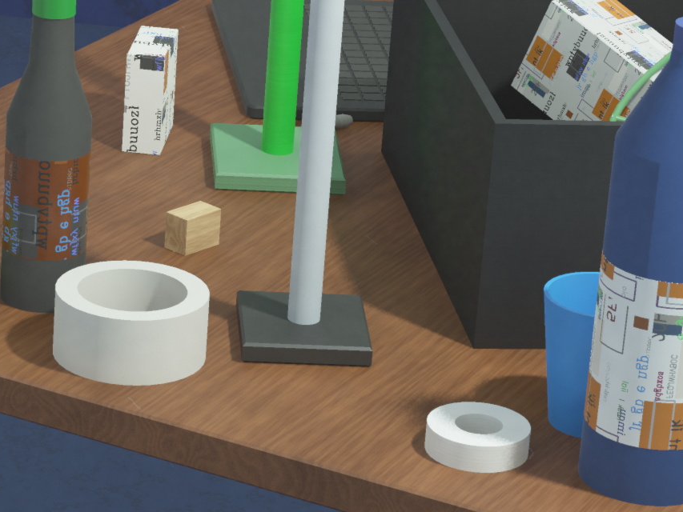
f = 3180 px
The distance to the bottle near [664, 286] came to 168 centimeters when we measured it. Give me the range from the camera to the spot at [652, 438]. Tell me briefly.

171 centimeters.

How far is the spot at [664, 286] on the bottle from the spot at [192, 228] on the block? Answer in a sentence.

It comes to 42 centimeters.

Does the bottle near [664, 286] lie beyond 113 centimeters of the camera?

yep

